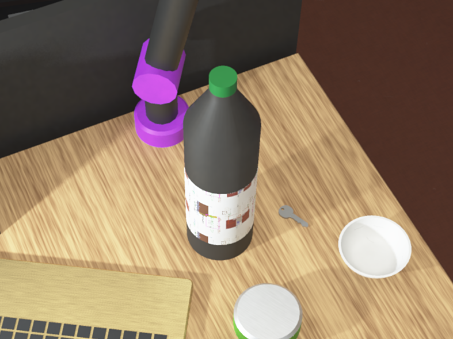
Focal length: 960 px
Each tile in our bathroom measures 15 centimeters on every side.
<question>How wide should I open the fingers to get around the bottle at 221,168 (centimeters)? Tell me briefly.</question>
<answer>Close to 8.5 centimeters.</answer>
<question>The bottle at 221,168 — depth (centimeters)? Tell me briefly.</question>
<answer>The bottle at 221,168 sits about 107.1 centimeters away.</answer>
